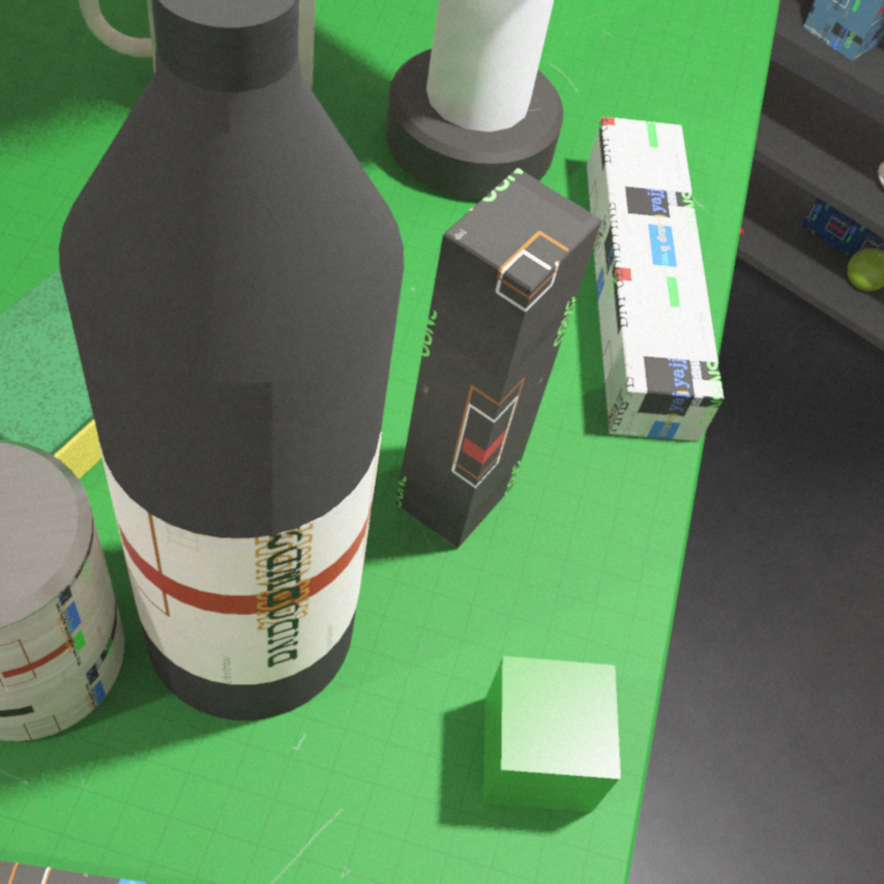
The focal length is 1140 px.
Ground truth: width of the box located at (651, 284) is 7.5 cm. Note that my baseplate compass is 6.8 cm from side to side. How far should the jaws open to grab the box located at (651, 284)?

7.5 cm

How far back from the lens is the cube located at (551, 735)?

Approximately 59.2 cm

